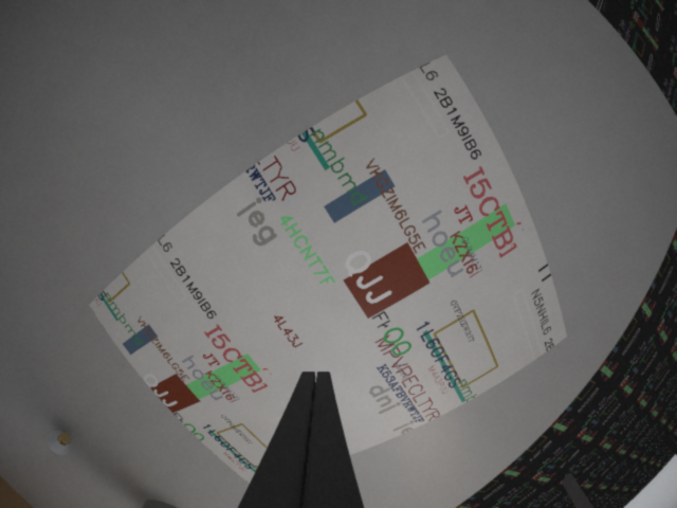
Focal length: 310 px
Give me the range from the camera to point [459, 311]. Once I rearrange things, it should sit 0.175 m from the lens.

Maybe 0.18 m.

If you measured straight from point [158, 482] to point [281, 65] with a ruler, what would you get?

approx 0.4 m

